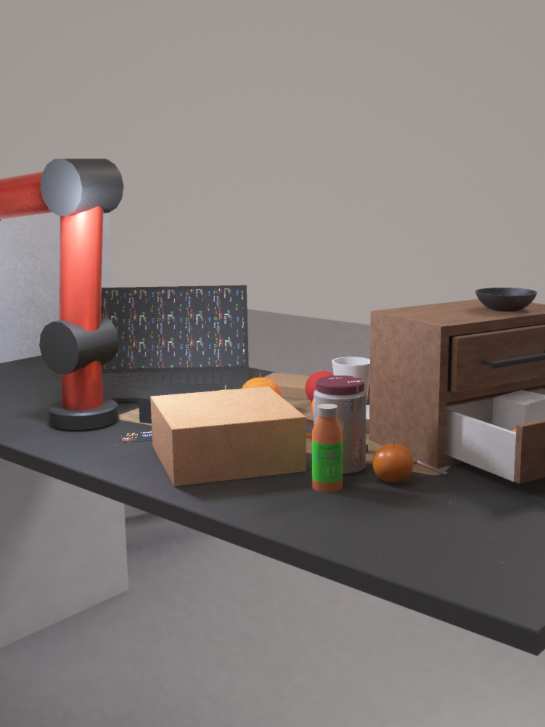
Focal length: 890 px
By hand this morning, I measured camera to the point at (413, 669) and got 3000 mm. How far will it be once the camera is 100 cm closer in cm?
200 cm
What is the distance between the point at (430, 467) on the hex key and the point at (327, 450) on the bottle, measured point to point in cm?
27 cm
